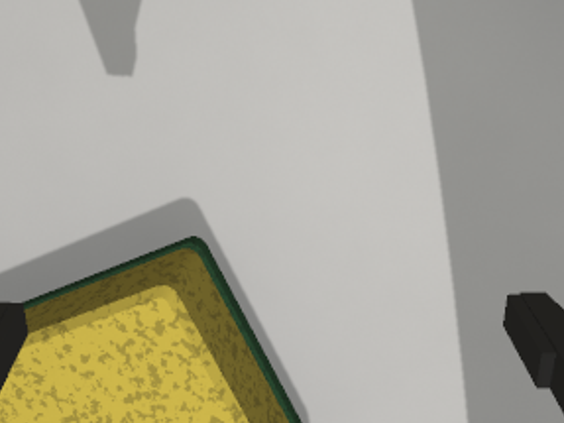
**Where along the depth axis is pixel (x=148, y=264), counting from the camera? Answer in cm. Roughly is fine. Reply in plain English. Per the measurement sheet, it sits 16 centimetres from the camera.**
The depth is 16 centimetres.

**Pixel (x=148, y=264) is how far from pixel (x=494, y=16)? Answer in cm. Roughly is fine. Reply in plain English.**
9 centimetres

